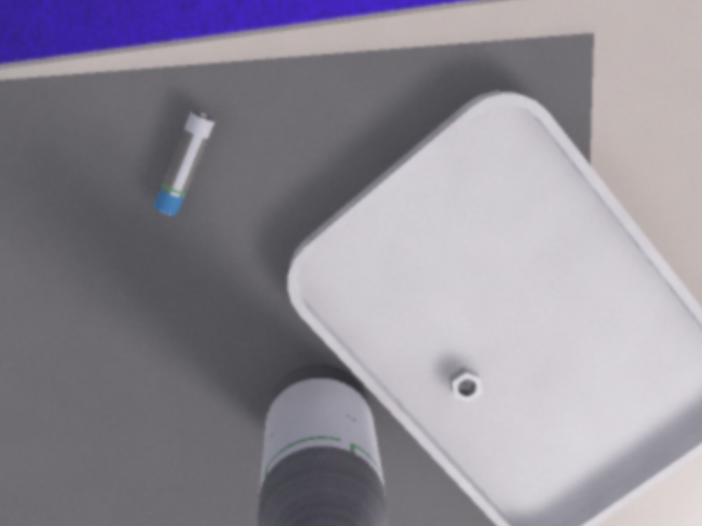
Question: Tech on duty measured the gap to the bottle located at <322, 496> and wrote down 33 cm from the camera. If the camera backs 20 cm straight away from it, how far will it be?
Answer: 53 cm

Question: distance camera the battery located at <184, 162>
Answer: ~38.8 cm

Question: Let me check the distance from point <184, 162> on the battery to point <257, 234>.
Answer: ~5.5 cm

